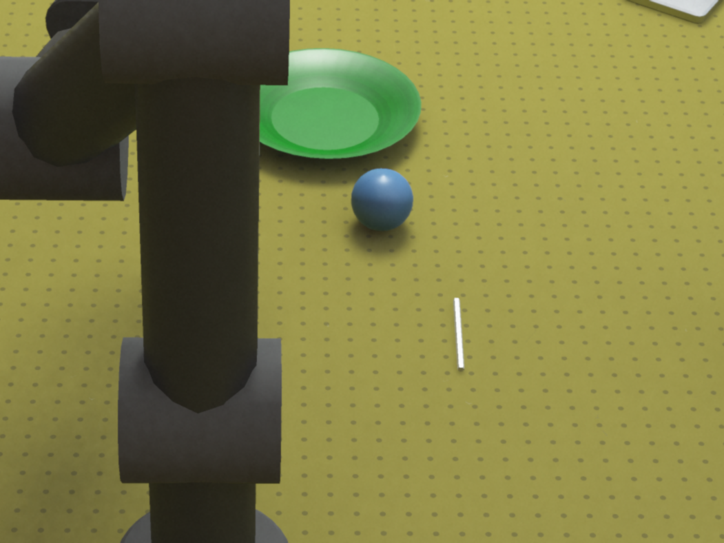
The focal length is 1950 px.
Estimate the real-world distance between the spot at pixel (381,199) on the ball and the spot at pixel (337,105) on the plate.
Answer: I'd say 19.4 centimetres.
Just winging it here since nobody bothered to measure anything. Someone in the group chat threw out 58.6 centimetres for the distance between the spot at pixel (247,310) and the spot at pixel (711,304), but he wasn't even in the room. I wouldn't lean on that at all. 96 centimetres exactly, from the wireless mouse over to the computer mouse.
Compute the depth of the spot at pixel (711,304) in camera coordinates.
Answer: It's 158.9 centimetres away.
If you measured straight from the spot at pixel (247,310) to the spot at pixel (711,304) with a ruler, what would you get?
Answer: Roughly 56.1 centimetres.
